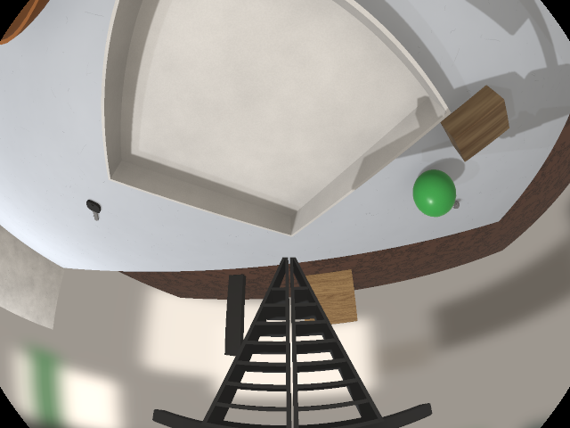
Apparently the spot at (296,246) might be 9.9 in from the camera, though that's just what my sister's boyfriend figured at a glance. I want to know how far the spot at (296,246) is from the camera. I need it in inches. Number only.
10.4
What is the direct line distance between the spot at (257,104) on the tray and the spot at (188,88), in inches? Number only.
1.6
